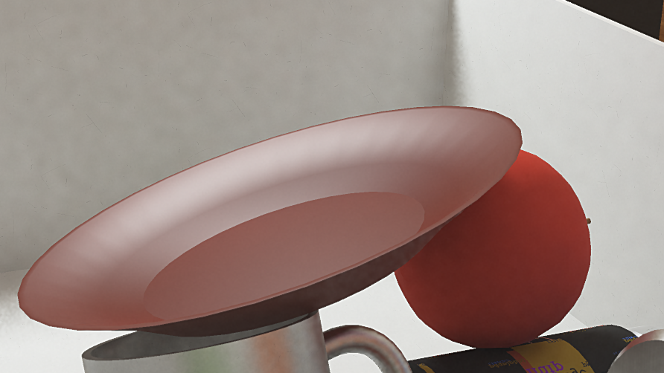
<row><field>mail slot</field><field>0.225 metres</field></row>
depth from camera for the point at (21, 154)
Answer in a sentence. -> I'd estimate 0.82 metres.
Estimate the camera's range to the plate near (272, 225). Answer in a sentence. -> I'd say 0.578 metres.
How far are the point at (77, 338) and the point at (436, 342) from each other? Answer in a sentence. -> My estimate is 0.189 metres.
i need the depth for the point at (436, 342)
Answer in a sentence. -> It's 0.778 metres away.
